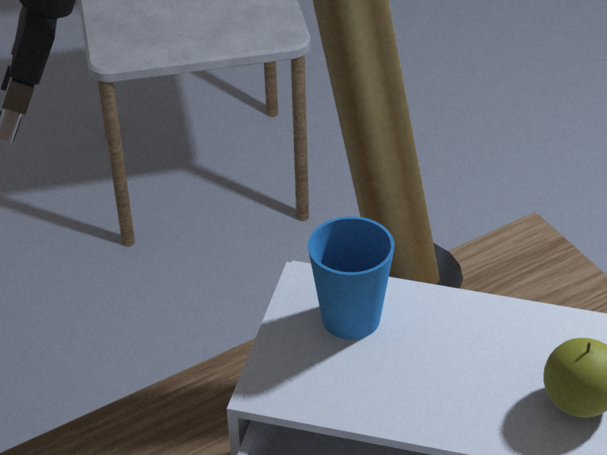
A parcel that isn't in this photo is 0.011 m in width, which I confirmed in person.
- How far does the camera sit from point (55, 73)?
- About 3.62 m
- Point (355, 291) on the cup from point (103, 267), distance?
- About 1.91 m
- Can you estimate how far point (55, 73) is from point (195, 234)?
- About 0.71 m
